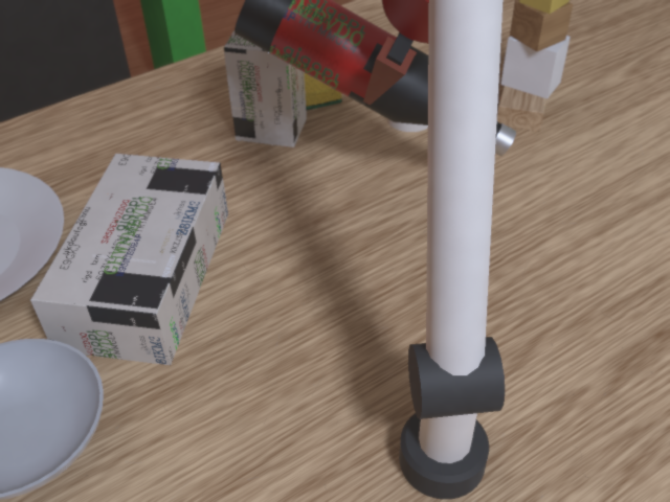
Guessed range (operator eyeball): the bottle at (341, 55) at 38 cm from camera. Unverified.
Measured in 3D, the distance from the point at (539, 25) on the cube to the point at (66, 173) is 59.4 cm.
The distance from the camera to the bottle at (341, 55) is 76.4 cm.
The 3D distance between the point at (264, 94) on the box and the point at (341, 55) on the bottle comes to 19.1 cm.
